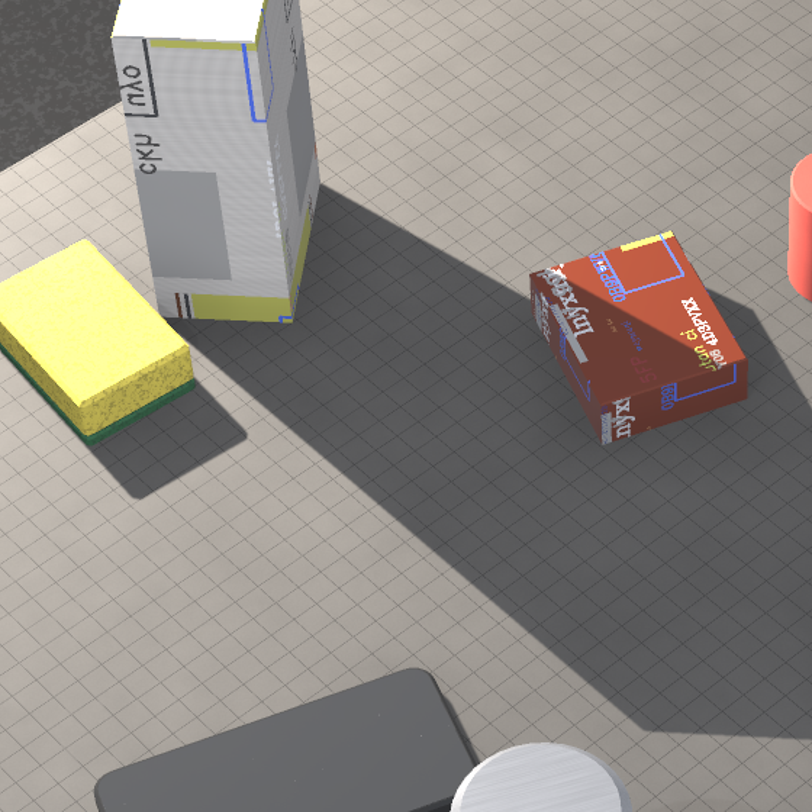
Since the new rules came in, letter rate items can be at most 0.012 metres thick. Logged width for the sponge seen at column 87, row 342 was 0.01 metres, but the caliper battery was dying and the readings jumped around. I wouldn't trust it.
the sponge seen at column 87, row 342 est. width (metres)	0.06
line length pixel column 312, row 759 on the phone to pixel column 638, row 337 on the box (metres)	0.25
